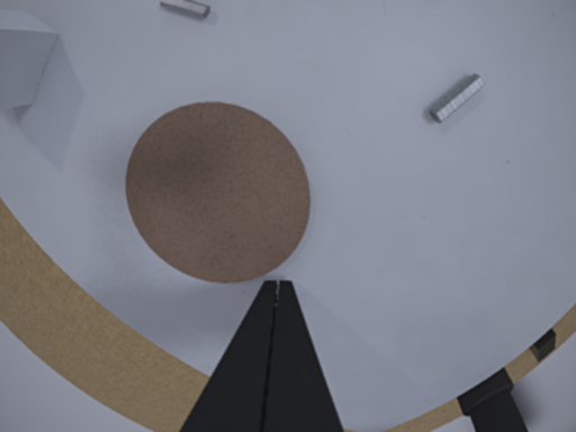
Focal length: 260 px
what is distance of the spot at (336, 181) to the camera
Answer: about 12.7 cm
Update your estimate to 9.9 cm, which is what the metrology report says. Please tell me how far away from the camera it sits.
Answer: 9.9 cm
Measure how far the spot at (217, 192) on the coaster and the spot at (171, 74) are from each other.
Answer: about 4.9 cm
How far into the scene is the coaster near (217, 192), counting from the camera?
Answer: about 9.8 cm
